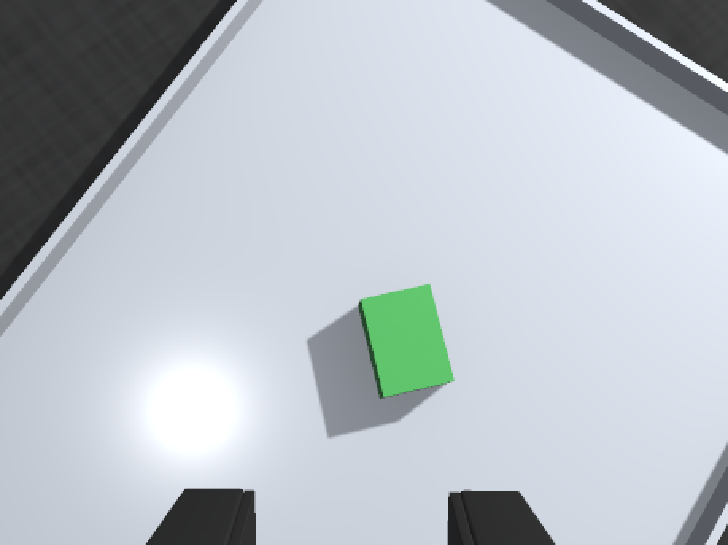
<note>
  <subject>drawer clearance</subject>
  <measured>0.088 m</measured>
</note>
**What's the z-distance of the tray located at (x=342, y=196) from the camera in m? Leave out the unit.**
0.211

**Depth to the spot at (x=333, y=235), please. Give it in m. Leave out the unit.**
0.208

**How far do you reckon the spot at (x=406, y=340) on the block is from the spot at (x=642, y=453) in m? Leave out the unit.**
0.069

